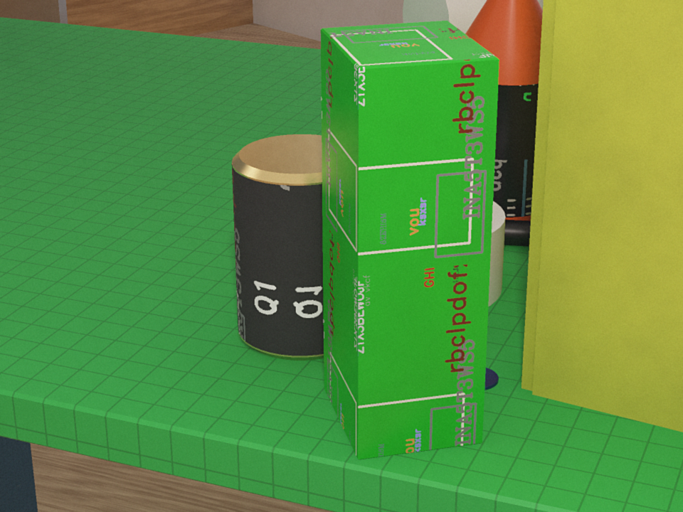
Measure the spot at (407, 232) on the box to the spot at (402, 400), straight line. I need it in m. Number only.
0.087
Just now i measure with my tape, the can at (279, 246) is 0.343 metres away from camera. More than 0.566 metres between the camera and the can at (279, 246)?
no
